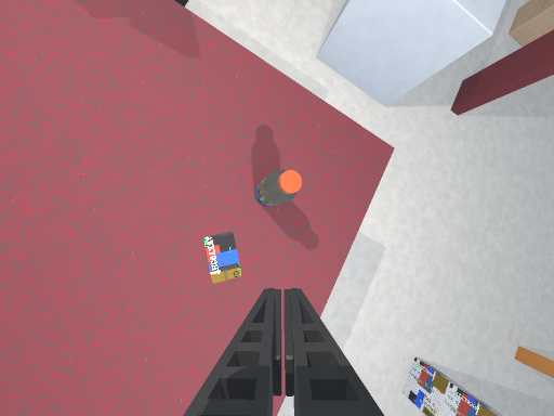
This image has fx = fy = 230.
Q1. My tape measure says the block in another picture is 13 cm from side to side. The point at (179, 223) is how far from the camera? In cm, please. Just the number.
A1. 41.5

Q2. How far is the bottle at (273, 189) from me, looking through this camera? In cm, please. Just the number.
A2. 32.6

